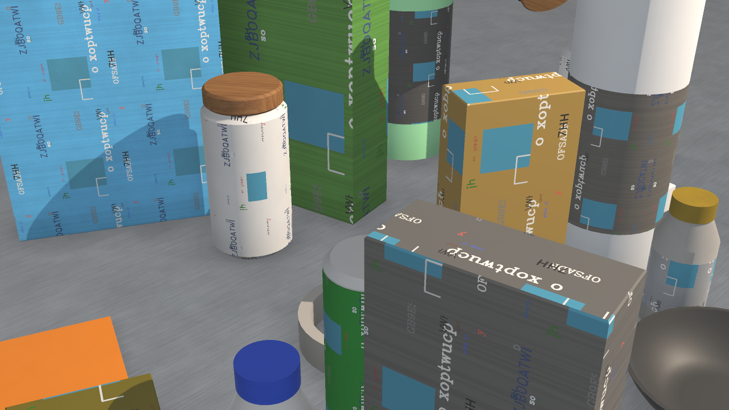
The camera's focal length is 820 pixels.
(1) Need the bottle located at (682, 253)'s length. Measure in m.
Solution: That's around 0.086 metres.
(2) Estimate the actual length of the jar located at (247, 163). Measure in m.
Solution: I'd put the jar located at (247, 163) at 0.151 metres.
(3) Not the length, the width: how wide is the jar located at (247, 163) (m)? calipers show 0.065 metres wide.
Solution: 0.065 metres, going by the figure you gave.
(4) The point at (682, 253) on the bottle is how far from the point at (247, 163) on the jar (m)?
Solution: 0.316 metres
